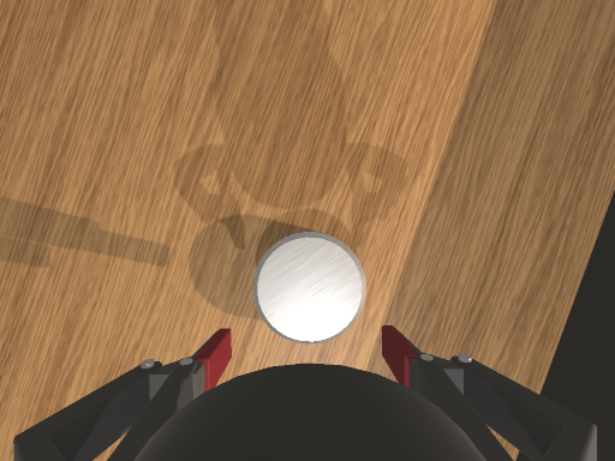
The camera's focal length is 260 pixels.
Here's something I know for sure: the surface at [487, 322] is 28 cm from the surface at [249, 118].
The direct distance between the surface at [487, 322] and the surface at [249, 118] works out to 28 cm.
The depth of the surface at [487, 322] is 23.6 cm.
